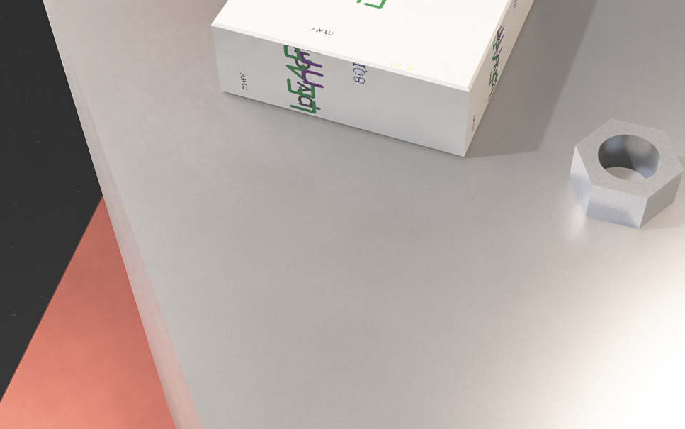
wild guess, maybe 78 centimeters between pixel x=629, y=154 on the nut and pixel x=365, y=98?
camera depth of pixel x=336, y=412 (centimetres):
27.5
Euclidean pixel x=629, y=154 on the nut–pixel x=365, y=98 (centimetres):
7.6
